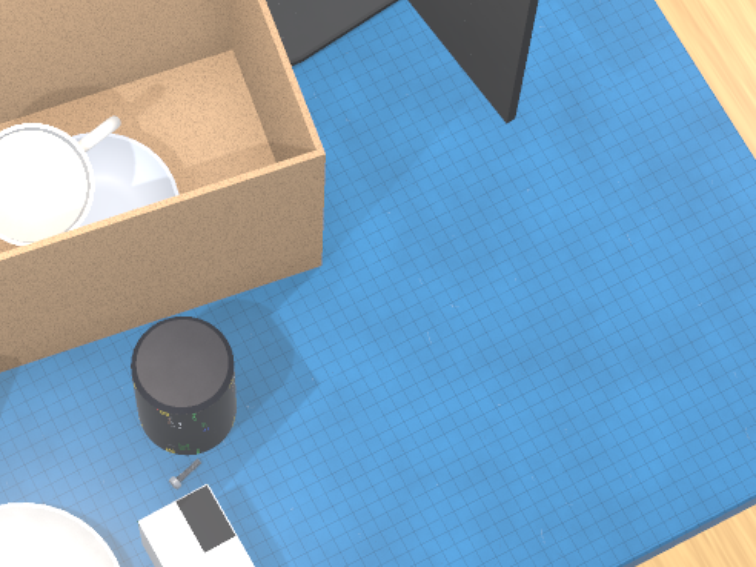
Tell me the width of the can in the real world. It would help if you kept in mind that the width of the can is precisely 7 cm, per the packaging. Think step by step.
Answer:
Actual size ≈ 7.0 cm (your figure)
Answer: 7.0 cm
